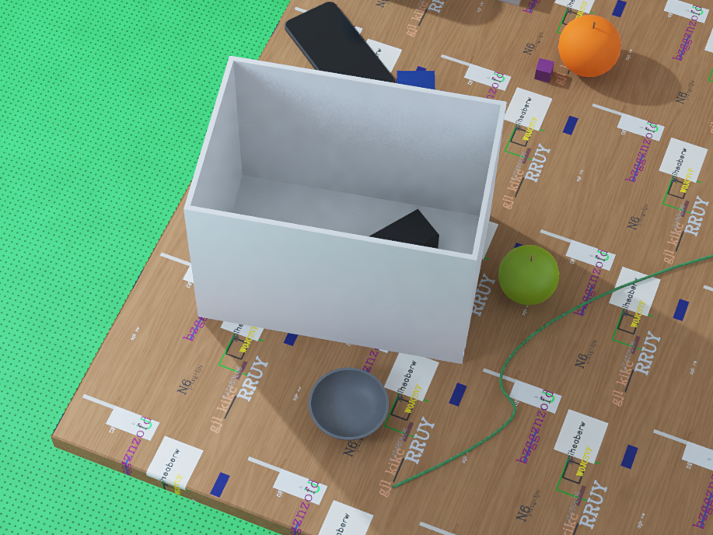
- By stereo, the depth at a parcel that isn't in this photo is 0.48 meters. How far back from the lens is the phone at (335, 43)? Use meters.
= 2.11
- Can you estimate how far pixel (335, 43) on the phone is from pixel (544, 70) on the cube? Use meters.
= 0.26
